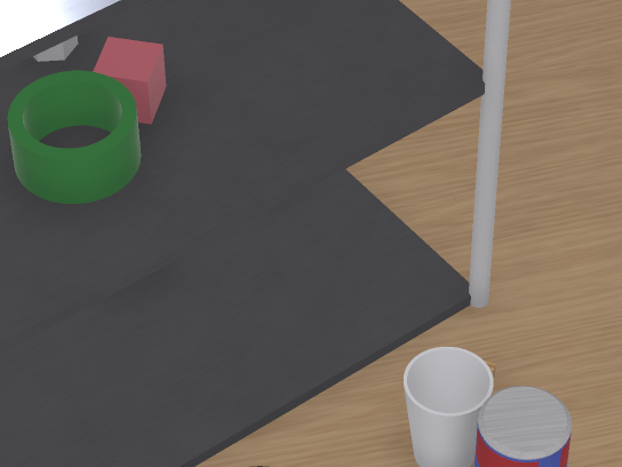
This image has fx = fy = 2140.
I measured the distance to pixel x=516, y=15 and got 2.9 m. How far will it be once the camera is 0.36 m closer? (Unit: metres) 2.54 m
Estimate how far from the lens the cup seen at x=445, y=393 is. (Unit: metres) 2.37 m
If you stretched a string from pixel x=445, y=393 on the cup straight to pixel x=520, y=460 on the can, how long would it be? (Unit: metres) 0.18 m
